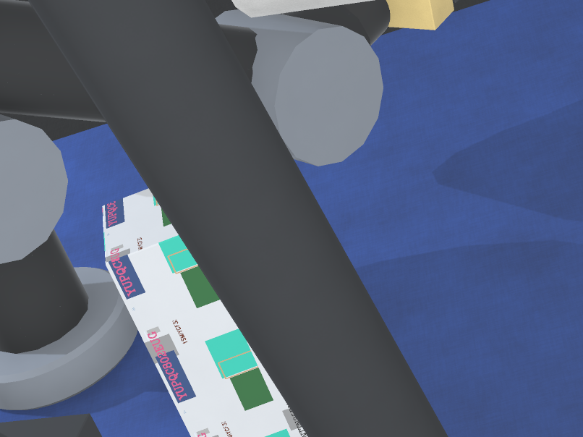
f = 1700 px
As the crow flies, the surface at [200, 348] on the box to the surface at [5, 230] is 231 millimetres.
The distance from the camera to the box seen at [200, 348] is 1047 millimetres.
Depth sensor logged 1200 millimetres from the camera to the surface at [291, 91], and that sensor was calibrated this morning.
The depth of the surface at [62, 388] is 1227 millimetres.
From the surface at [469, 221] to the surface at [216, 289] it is 600 millimetres.
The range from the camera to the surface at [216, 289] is 668 millimetres.
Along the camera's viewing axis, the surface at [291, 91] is 1200 millimetres out.
